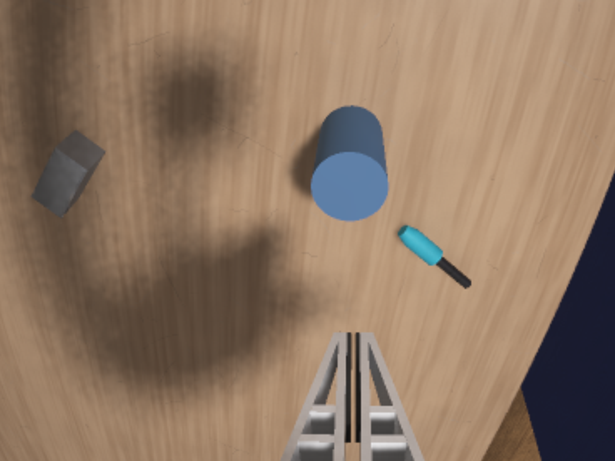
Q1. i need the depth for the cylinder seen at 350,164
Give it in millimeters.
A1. 223 mm.

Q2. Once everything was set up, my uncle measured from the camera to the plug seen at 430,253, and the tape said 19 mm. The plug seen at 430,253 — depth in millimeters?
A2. Roughly 302 mm. The 19 mm figure must have the wrong number or unit.

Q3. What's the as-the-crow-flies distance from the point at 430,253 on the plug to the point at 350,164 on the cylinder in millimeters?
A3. 103 mm

